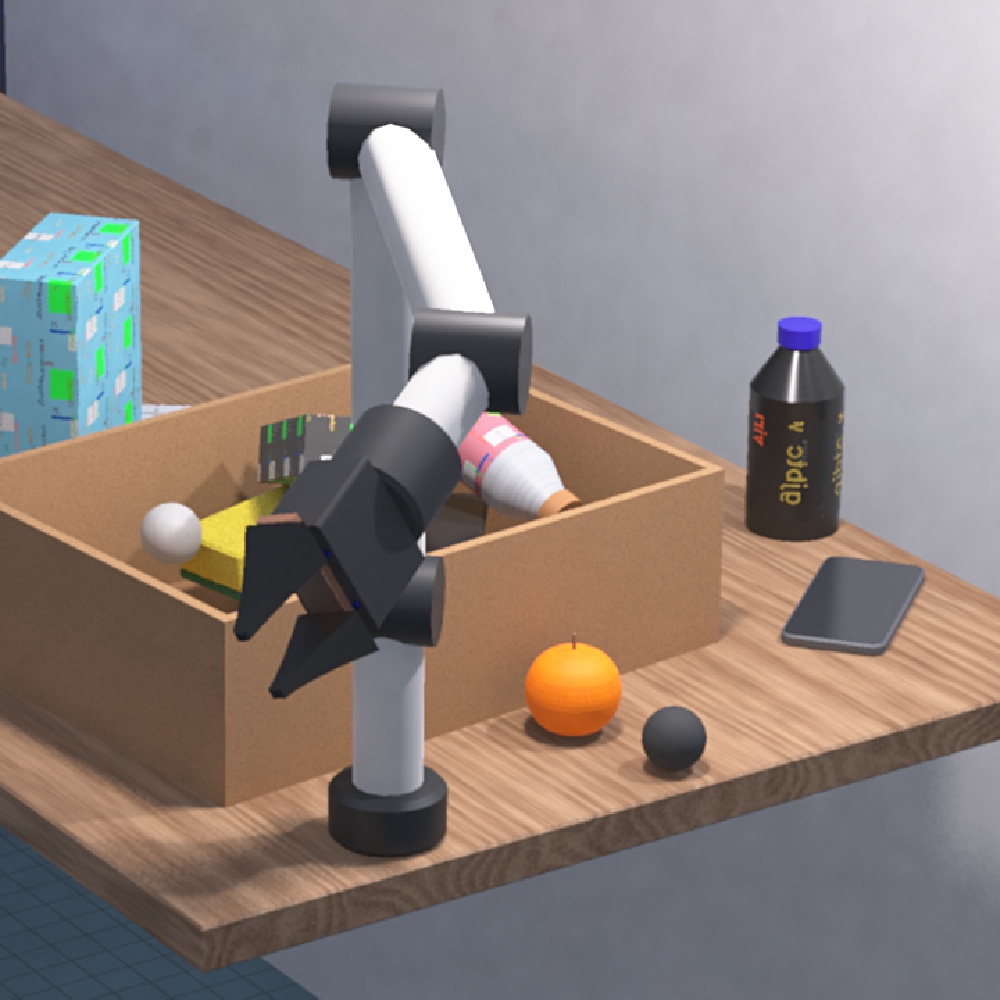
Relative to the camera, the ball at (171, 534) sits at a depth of 3.09 m.
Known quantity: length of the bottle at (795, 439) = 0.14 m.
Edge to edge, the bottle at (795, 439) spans 0.06 m.
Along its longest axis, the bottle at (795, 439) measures 0.14 m.
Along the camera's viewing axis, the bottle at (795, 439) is 3.01 m out.
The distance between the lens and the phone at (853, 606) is 2.92 m.
